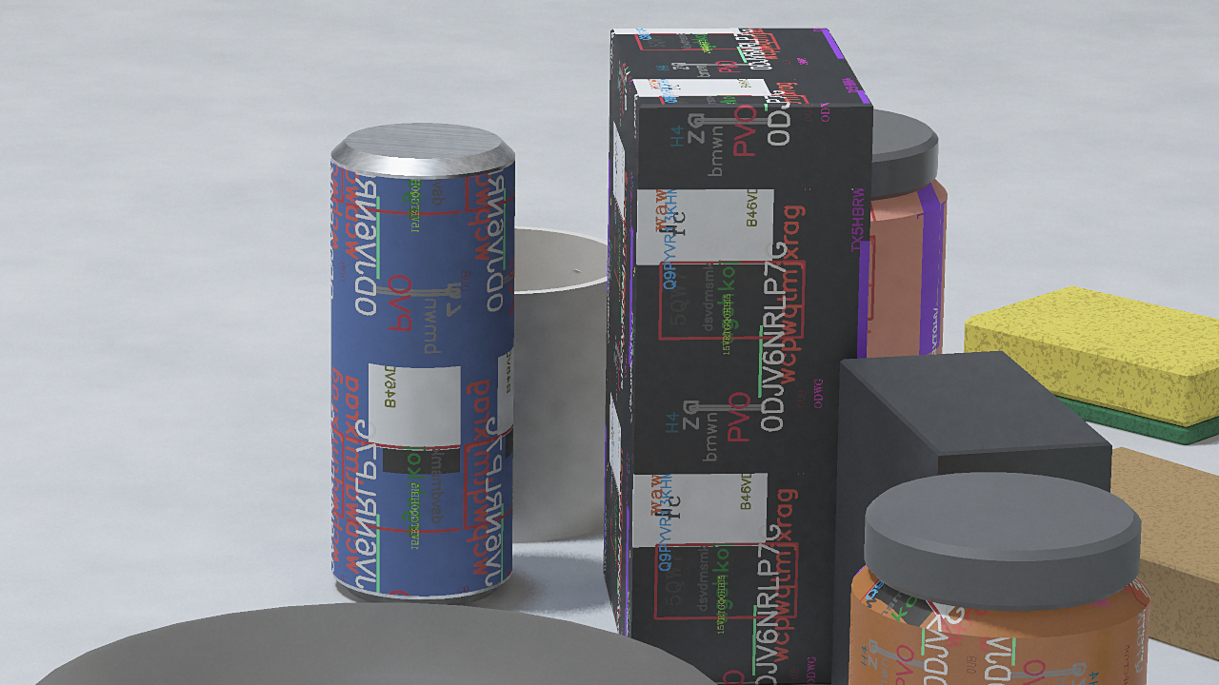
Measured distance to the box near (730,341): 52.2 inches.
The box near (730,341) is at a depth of 52.2 inches.
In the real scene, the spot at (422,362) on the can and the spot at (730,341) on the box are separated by 4.2 inches, point to point.
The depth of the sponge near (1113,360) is 62.7 inches.
